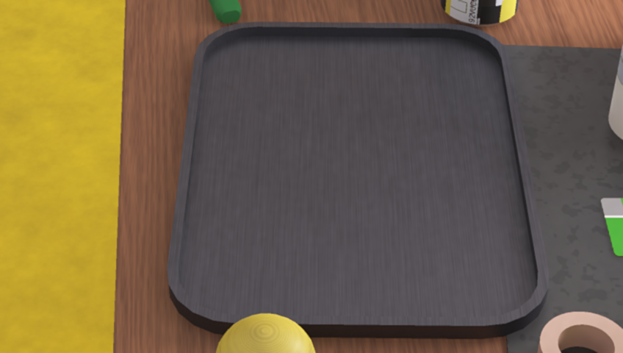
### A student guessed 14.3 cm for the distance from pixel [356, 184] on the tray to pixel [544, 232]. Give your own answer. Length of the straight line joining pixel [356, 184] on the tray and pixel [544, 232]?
12.7 cm

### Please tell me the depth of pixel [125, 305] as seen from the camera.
78.4 cm

